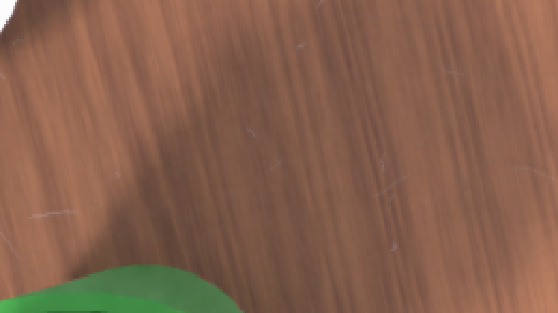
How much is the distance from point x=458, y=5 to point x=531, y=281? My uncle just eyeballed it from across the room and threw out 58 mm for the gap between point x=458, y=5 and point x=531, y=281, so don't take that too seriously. 76 mm.
